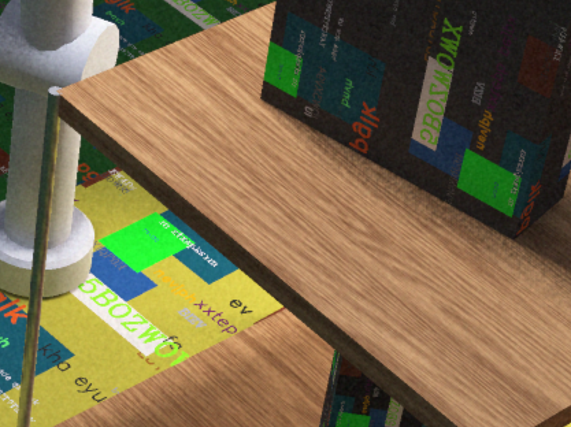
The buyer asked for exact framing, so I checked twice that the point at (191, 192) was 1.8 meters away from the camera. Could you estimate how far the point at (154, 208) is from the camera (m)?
approx. 2.41 meters

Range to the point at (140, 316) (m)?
approx. 2.29 meters

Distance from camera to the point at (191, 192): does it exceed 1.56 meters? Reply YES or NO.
YES

